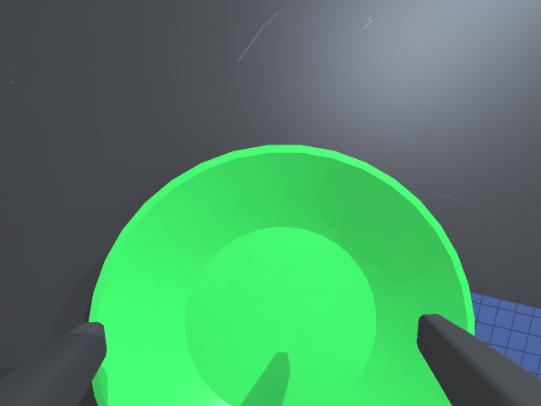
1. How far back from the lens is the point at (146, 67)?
6.9 in
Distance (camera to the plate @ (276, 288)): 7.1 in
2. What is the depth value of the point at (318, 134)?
7.4 in
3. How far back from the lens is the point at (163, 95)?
7.3 in
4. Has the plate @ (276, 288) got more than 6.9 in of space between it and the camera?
yes
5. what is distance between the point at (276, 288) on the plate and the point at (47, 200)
4.6 in
